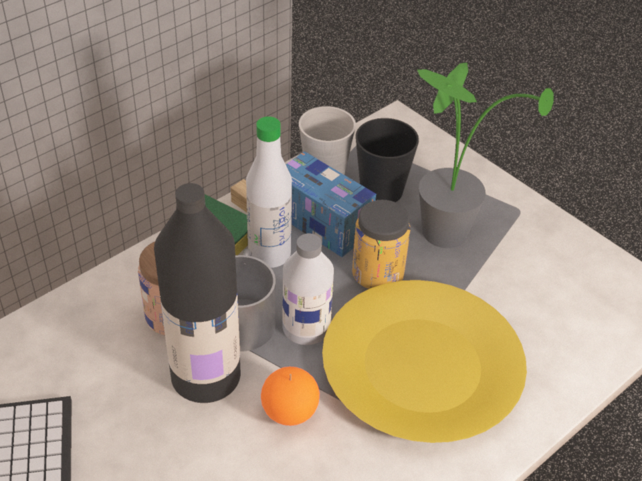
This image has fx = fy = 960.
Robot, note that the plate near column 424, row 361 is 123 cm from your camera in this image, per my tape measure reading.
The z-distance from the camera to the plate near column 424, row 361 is 123 cm.
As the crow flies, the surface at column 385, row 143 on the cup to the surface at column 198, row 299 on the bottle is 50 cm.
